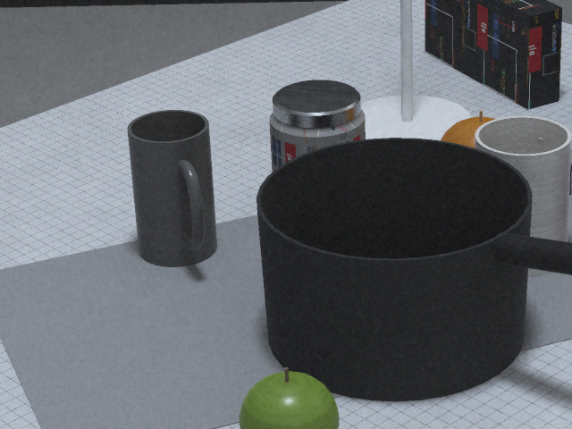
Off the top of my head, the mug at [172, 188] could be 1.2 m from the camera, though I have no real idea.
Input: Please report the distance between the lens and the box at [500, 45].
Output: Looks like 1.632 m.
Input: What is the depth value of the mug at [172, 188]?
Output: About 1.329 m from the camera.
